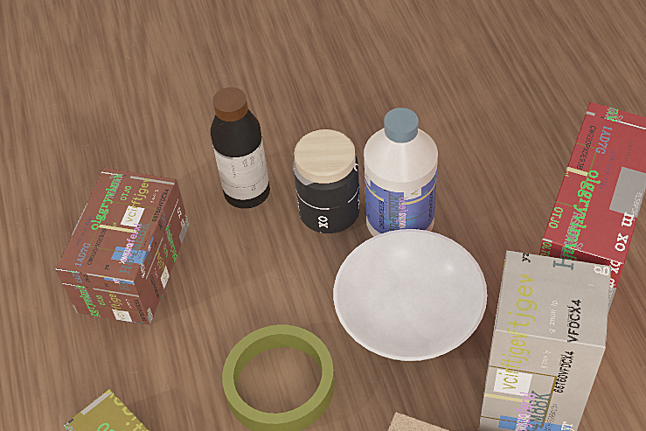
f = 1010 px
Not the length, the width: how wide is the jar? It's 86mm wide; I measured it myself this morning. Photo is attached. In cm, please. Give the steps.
Actual span = 8.6 cm (from the question)
No estimate is needed, so the answer is 8.6 cm.
